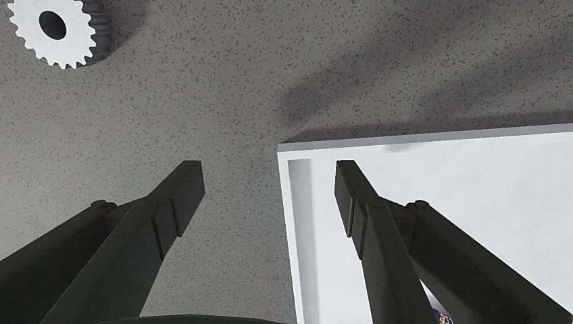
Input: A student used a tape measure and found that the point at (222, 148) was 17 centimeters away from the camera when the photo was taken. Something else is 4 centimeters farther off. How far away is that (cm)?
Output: 21 centimeters
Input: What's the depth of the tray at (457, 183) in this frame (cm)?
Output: 17.2 centimeters
